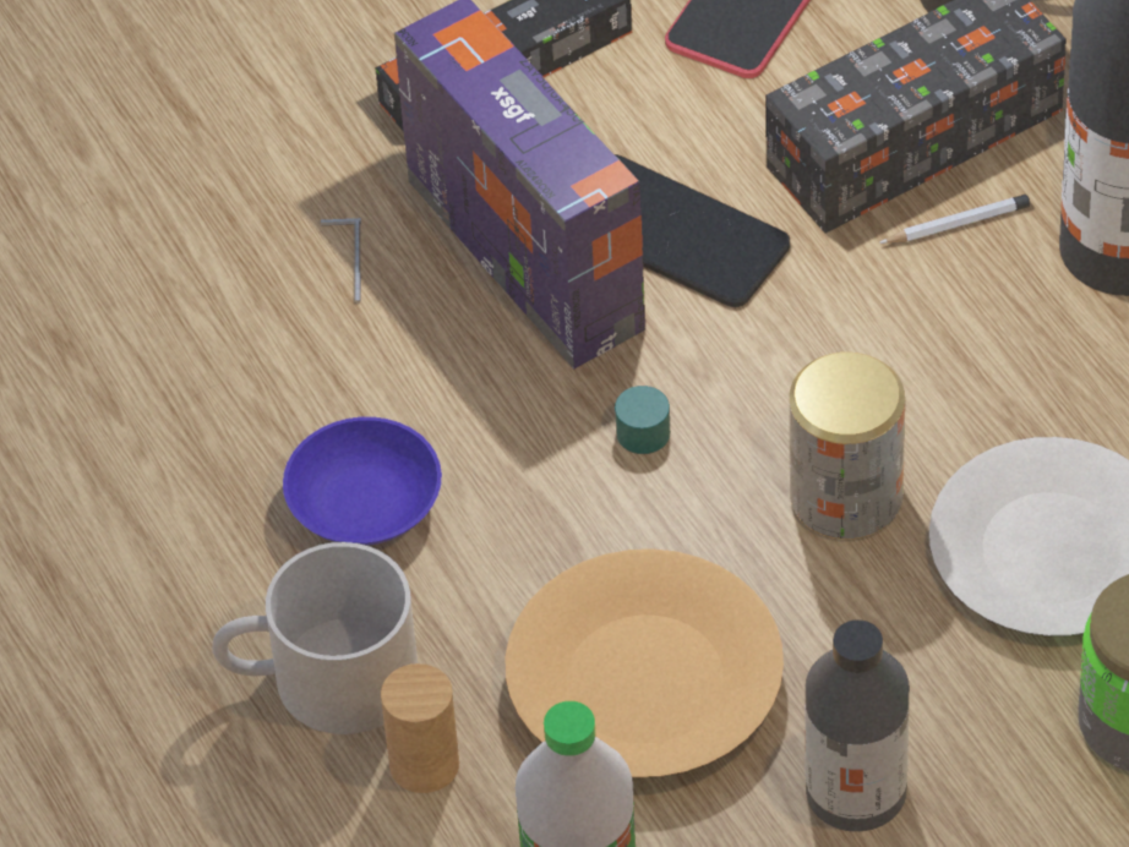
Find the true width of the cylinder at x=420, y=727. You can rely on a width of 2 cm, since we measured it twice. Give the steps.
Physical span: about 2.0 cm (your figure)
There's nothing to calculate: the width is 2.0 cm.
